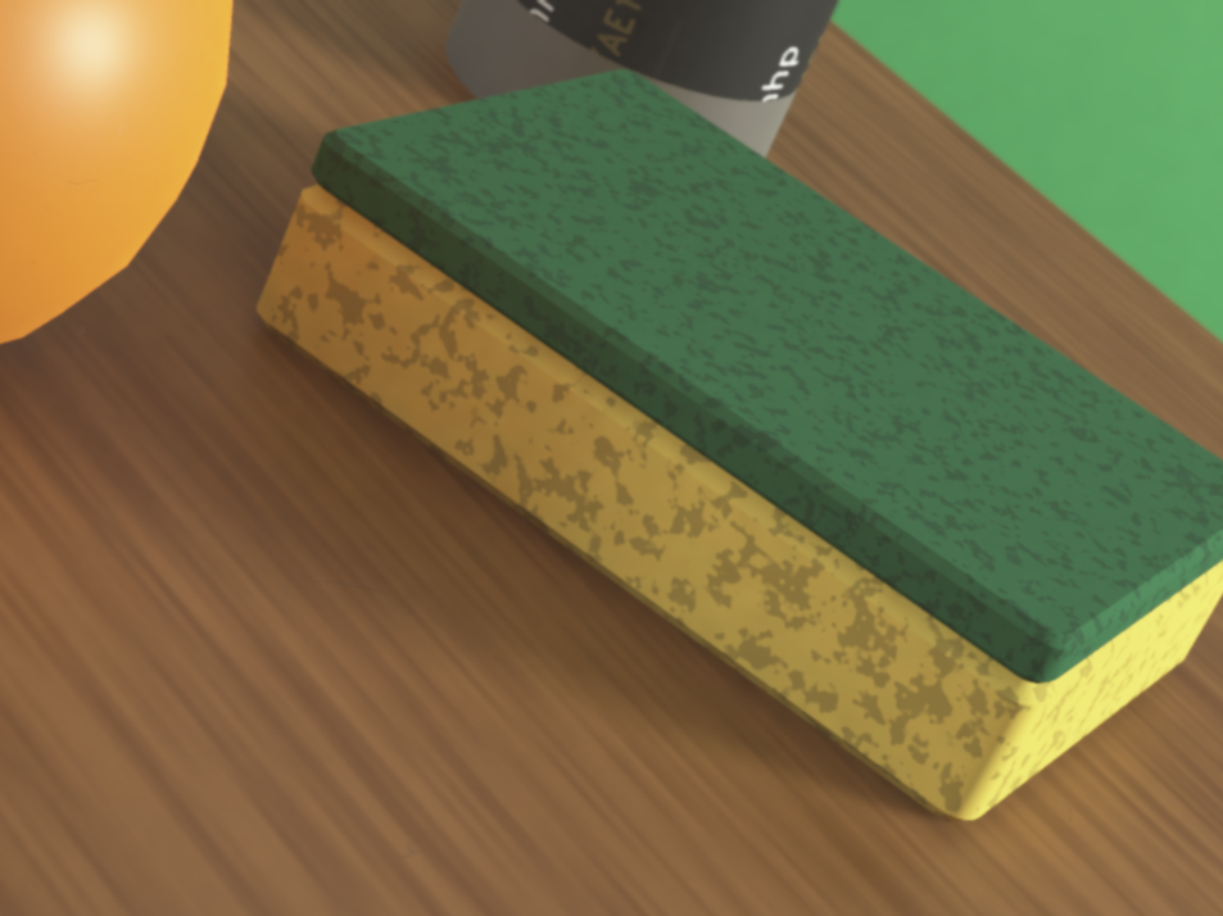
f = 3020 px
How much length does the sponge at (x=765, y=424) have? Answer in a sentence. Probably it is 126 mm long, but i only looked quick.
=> The true length of the sponge at (x=765, y=424), not its pixel size, is 107 mm.
